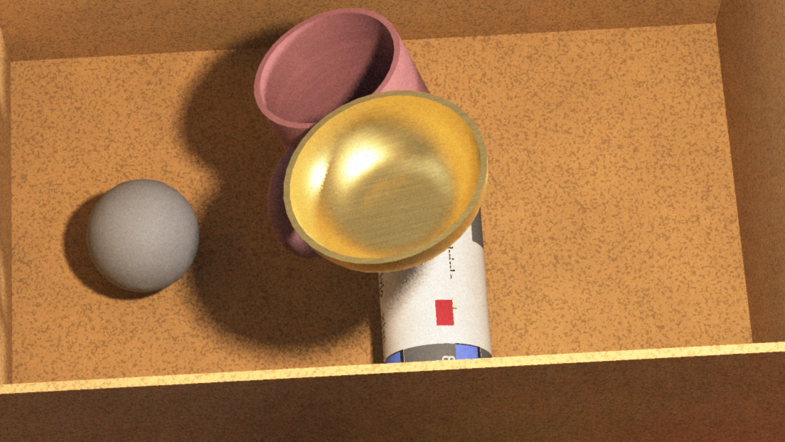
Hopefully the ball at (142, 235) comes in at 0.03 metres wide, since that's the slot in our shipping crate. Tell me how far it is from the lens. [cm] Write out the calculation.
Real span ≈ 5.6 cm
Endpoints: (103, 275), (182, 195)
Span in the image = √((182 − 103)² + (275 − 195)²) = 112 px
Focal length ≈ 2720 px
Distance = focal length × real span / span in the image = 2720 × 5.6 / 112 = 136.0 cm
